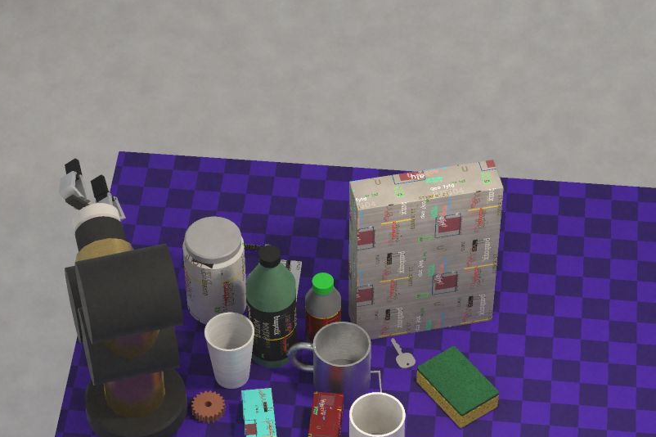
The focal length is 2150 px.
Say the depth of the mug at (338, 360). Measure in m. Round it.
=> The mug at (338, 360) sits about 3 m away.
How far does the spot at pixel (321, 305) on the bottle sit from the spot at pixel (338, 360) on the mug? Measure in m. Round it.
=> The distance is about 0.1 m.
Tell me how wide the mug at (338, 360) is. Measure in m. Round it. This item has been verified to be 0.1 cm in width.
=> Roughly 0.1 m. The 0.1 cm figure must have the wrong number or unit.
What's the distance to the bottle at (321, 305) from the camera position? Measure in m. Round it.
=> Around 3 m.
